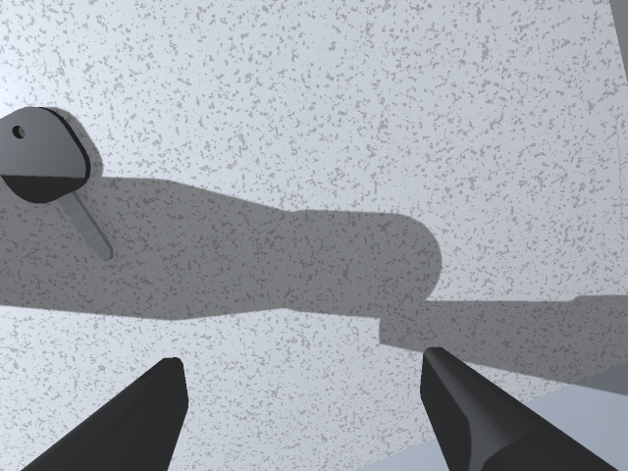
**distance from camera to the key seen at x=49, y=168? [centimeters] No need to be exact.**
12 centimeters.

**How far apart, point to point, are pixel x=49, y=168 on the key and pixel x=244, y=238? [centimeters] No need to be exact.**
7 centimeters.

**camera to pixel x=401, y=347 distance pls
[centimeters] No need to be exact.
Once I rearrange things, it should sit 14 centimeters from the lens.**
15 centimeters.

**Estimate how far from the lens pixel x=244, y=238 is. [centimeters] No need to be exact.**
13 centimeters.

